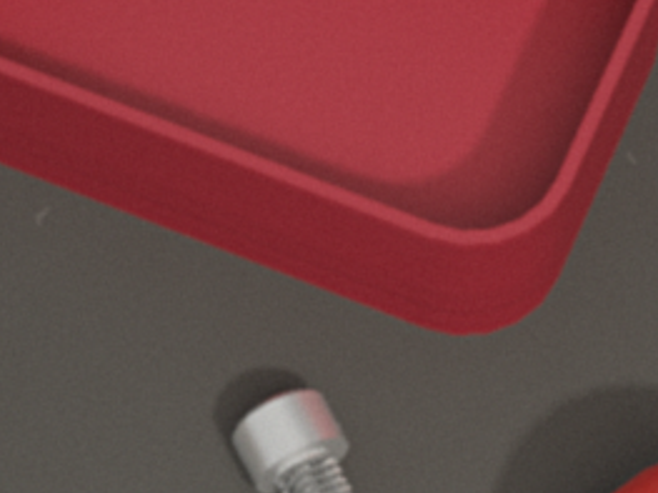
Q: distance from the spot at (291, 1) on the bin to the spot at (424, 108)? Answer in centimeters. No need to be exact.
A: 5 centimeters
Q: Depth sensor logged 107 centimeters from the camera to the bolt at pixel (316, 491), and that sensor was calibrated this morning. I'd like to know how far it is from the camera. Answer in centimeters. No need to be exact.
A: 107 centimeters
